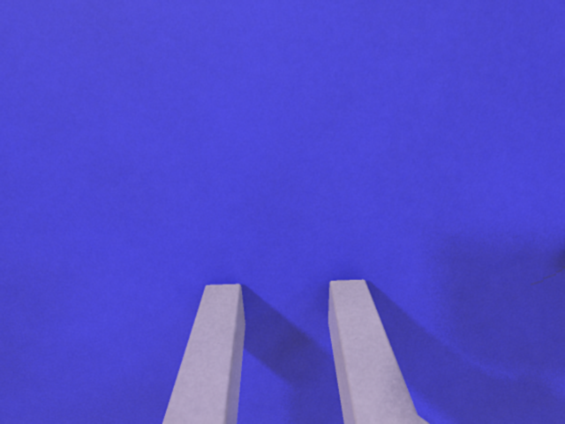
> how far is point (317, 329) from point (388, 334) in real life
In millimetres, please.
Estimated: 19 mm.
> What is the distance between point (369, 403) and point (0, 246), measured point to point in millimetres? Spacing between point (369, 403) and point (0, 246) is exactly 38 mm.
That's given as 38 mm.
